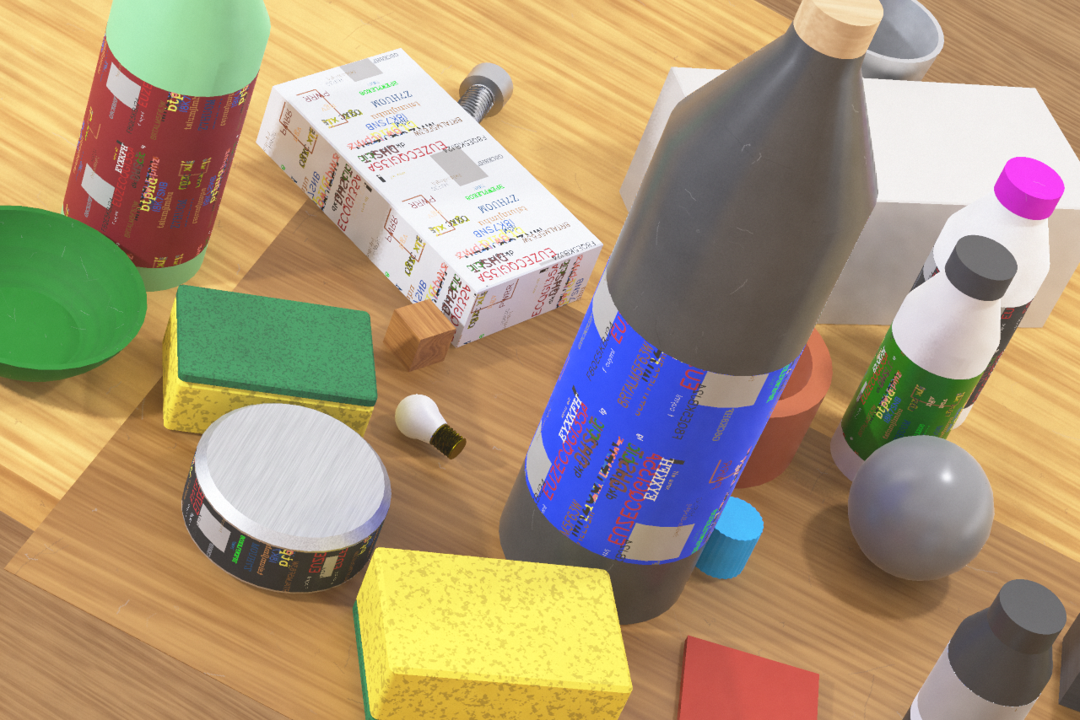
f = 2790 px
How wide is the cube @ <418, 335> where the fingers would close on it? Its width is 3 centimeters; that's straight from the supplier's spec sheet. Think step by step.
True size = 3.0 cm (as stated)
Answer: 3.0 cm
